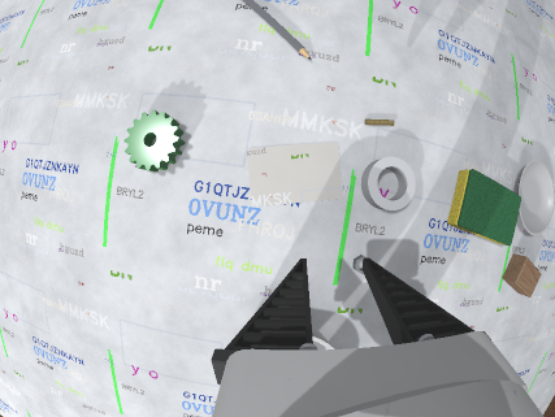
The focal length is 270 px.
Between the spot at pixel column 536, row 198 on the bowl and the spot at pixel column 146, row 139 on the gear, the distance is 49.1 cm.
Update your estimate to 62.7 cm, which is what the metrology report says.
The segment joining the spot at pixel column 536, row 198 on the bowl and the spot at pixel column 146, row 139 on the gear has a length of 62.7 cm.
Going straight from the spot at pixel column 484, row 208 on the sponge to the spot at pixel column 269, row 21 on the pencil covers 38.6 cm.
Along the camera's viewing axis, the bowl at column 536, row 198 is 33.5 cm out.
